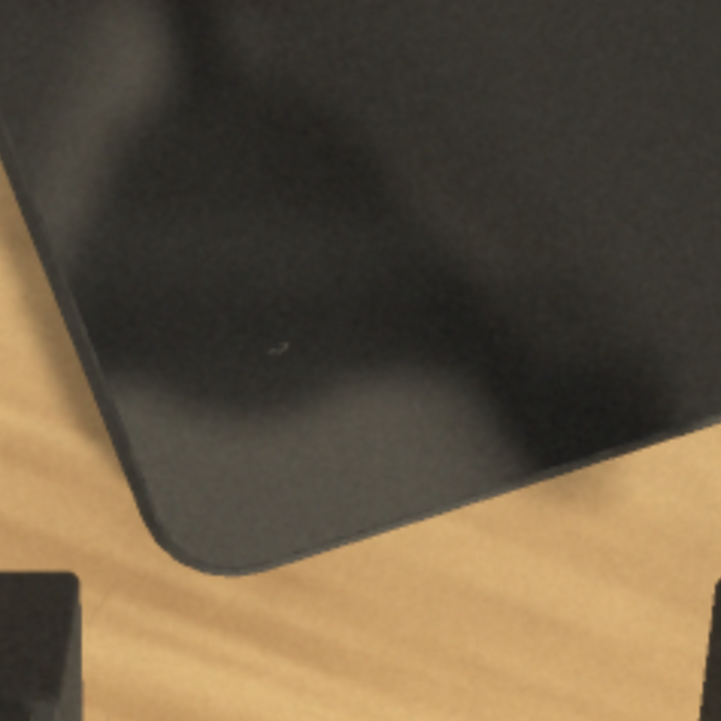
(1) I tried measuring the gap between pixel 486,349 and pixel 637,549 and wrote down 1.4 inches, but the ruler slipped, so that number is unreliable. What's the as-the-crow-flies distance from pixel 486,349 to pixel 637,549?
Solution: about 1.3 inches
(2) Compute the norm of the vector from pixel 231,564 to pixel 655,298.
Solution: about 1.9 inches
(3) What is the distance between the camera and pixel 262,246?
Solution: about 4.9 inches
